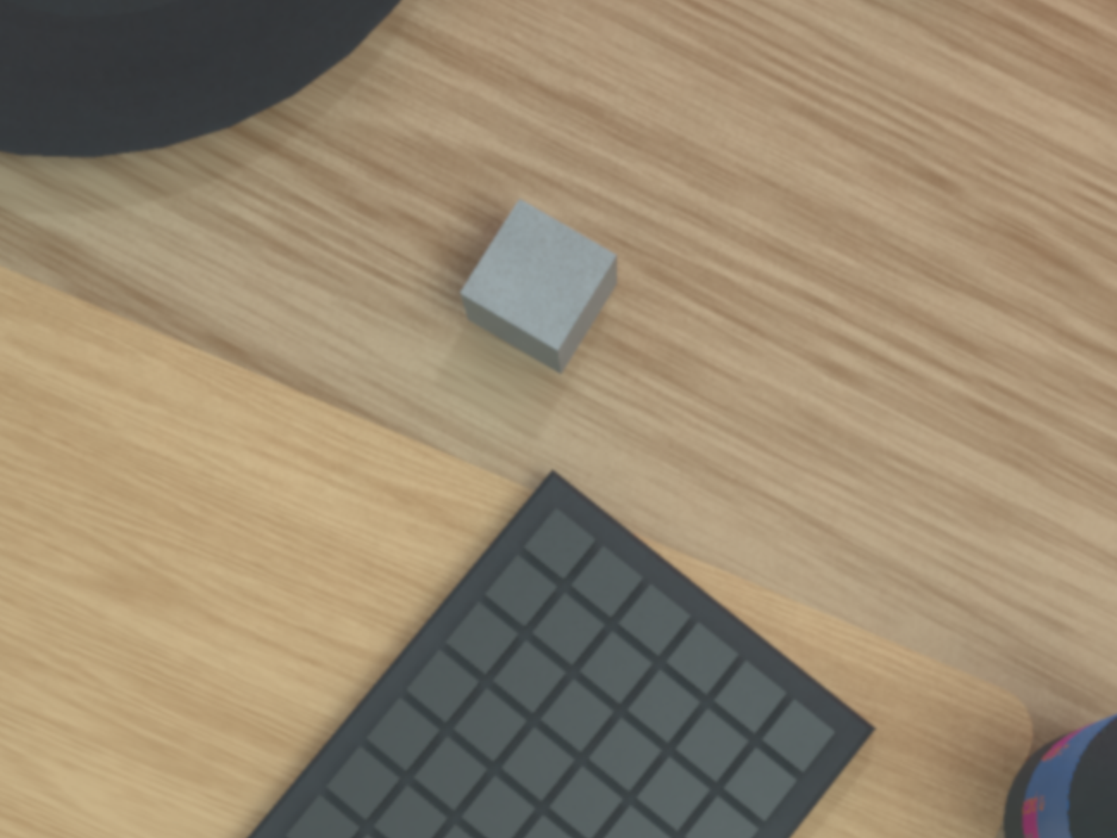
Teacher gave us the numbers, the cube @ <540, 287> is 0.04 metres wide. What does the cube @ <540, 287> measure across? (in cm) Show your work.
Real size = 4.0 cm (from the question)
No estimate is needed, so the answer is 4.0 cm.
